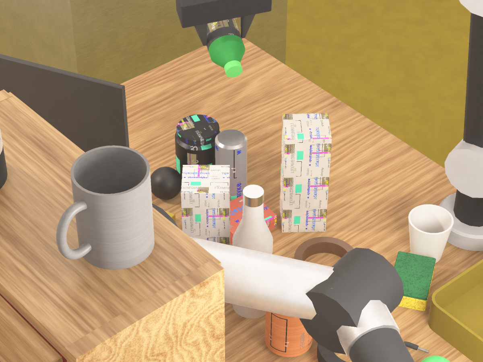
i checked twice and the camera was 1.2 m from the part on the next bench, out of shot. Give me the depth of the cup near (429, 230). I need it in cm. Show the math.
Actual size ≈ 6.5 cm
Endpoints: (408, 223), (447, 238)
Apparent size = √((447 - 408)² + (238 - 223)²) = 42 px
Focal length ≈ 1150 px
Depth = focal length · actual size / apparent size = 1150 · 6.5 / 42 = 178.0 cm
